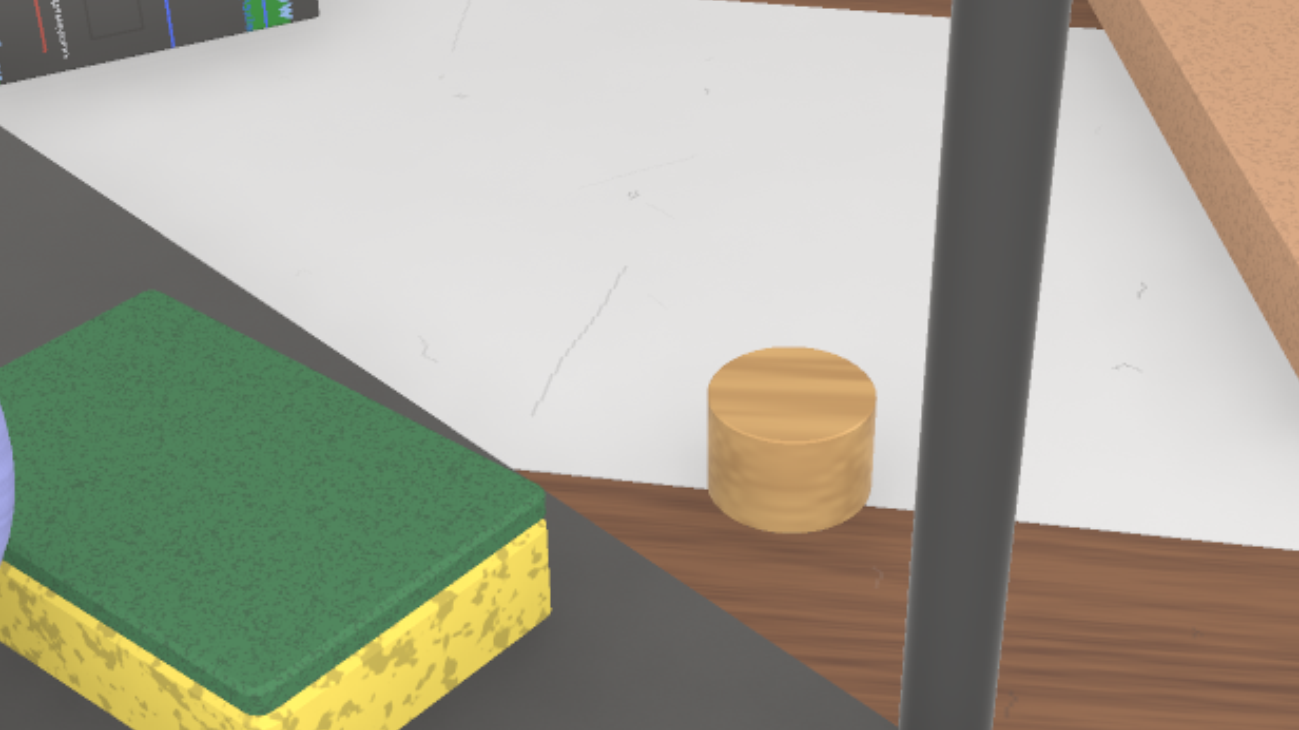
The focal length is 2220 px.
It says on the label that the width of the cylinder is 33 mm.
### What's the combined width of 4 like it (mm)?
That comes to 132 mm.

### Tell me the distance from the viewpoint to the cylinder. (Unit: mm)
Depth: 430 mm.

